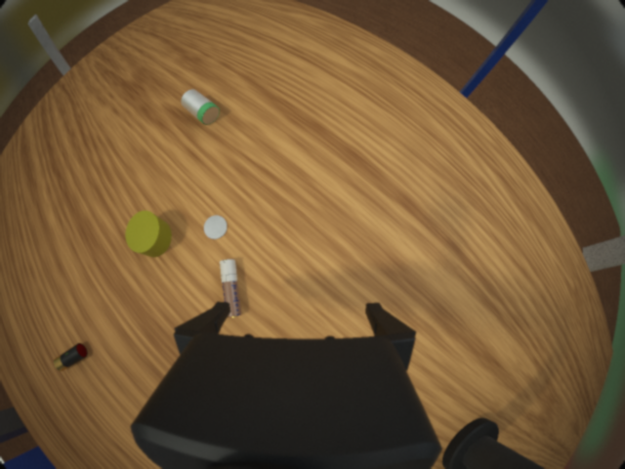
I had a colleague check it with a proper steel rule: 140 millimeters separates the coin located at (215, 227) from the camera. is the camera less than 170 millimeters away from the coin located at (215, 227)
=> Yes
